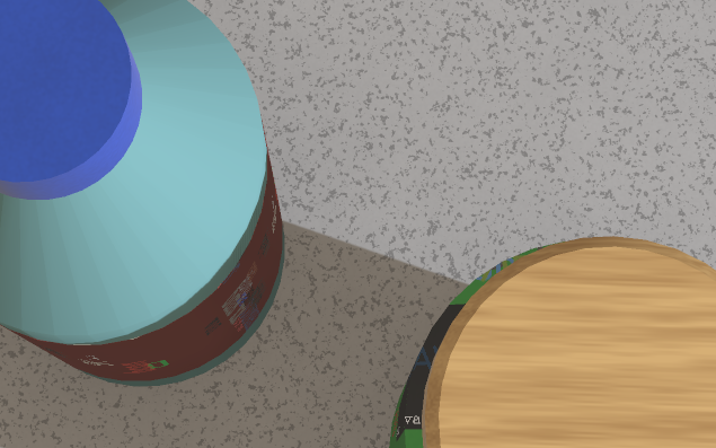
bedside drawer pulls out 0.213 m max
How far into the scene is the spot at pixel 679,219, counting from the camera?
The camera is 0.38 m from the spot at pixel 679,219.
